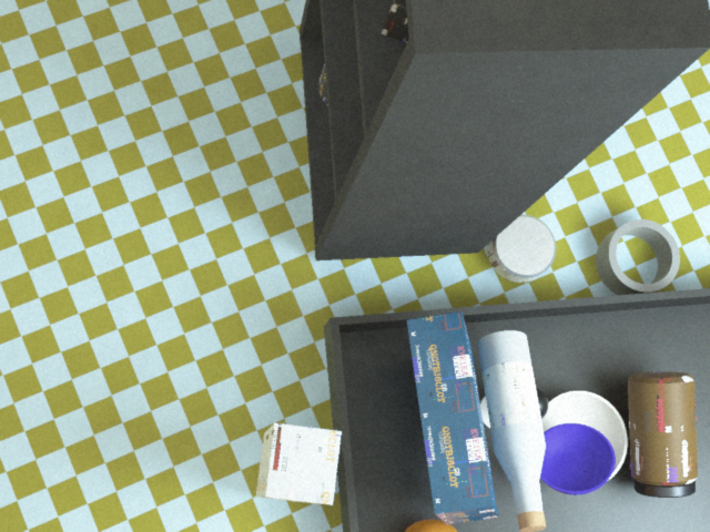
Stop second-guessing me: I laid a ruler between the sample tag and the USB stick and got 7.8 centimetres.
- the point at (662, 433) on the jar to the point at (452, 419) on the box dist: 30.9 centimetres
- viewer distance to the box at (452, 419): 118.3 centimetres
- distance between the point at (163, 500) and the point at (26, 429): 18.5 centimetres
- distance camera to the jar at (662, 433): 133.1 centimetres
